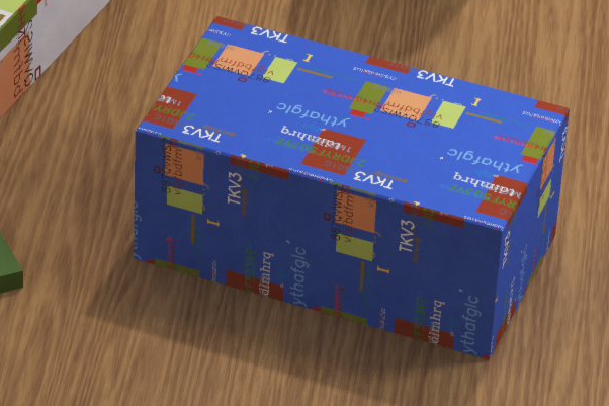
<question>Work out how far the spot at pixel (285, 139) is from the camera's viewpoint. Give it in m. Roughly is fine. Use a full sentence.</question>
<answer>The camera sees the spot at pixel (285, 139) at a depth of 1.4 m.</answer>
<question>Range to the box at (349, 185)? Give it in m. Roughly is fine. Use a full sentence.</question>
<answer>The z-distance from the camera to the box at (349, 185) is 1.4 m.</answer>
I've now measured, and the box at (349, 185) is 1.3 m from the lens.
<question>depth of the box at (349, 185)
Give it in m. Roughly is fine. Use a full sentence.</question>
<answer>Along the camera's viewing axis, the box at (349, 185) is 1.3 m out.</answer>
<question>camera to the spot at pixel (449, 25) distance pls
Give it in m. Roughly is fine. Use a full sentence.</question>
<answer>The camera sees the spot at pixel (449, 25) at a depth of 1.5 m.</answer>
